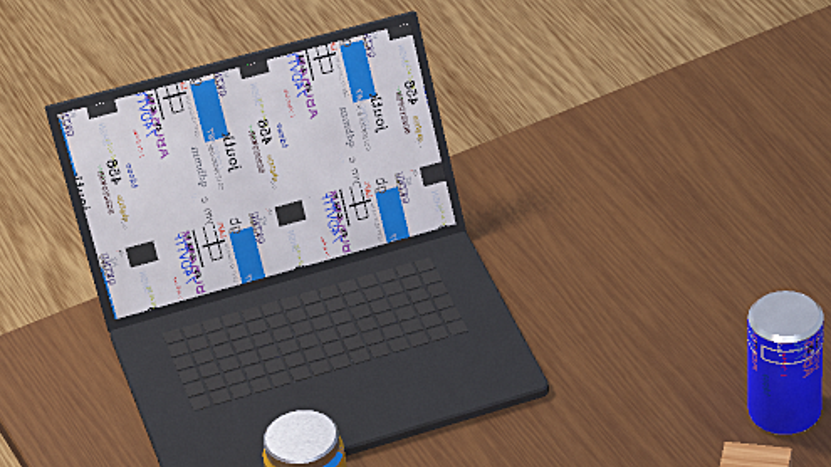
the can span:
13 centimeters
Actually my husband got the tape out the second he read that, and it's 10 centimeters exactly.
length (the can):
10 centimeters
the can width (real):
5 centimeters
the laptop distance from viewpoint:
196 centimeters
